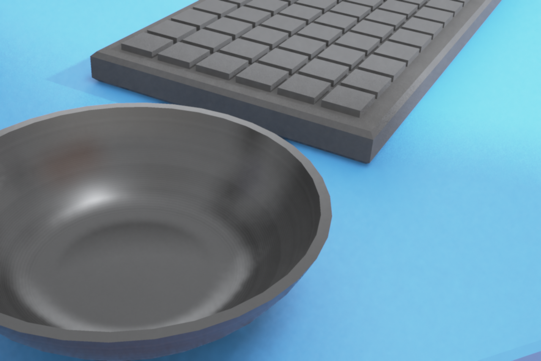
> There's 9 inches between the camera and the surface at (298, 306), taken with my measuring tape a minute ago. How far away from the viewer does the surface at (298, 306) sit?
9 inches
